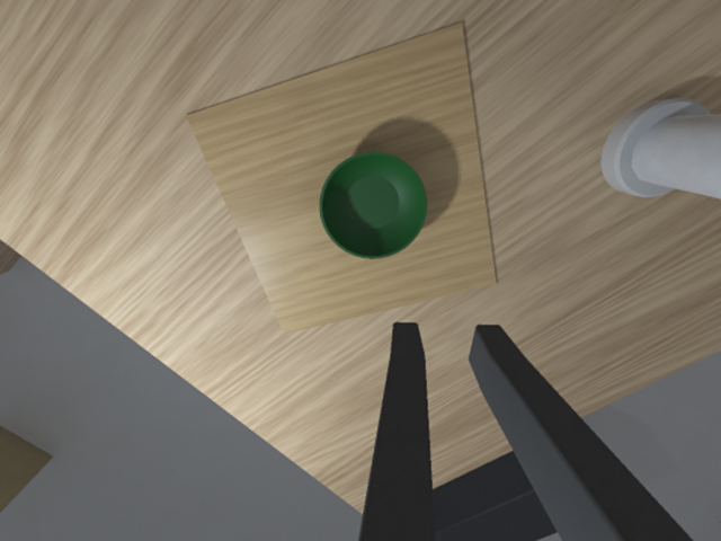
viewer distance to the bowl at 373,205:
35.5 cm
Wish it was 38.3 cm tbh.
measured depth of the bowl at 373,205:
35.5 cm
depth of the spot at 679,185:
27.9 cm
